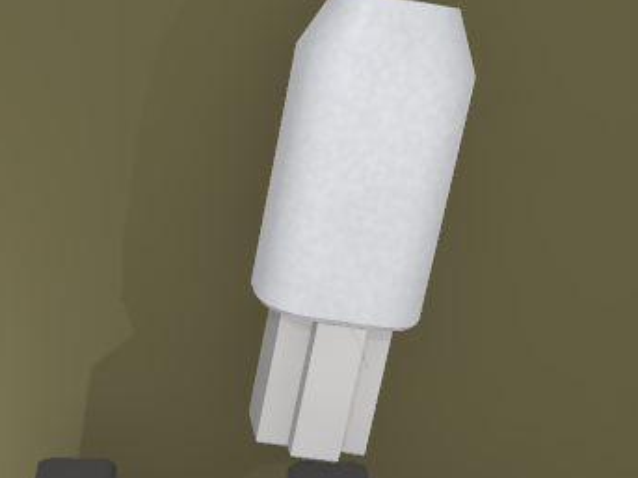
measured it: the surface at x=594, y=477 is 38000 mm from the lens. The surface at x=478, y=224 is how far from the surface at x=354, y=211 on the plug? 22 mm.
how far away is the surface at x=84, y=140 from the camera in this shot 103 mm.
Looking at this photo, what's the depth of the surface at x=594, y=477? It looks closer to 125 mm, so I'd double-check that 38000 mm.
